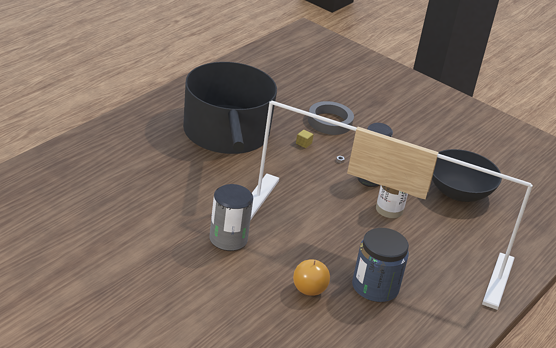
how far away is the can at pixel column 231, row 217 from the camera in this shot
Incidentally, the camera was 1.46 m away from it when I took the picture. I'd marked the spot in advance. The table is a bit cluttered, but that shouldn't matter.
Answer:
1.46 m
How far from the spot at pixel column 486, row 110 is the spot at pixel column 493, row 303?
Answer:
0.57 m
